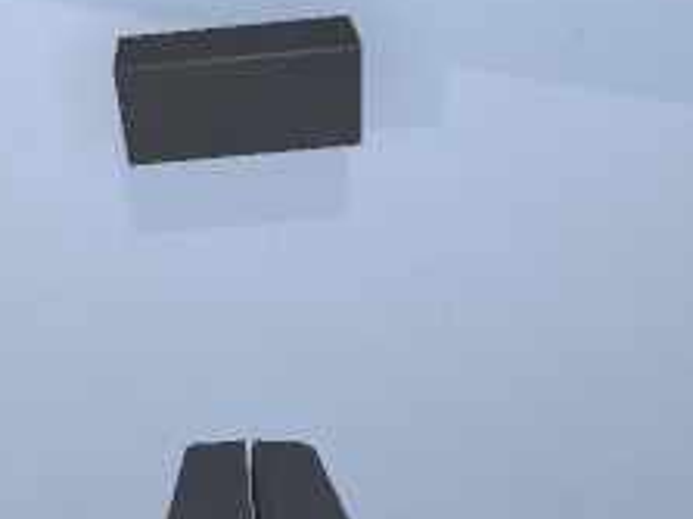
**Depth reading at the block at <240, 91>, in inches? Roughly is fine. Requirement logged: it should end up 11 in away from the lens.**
approximately 13 in

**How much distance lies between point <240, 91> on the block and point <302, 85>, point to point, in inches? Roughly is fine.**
approximately 1 in

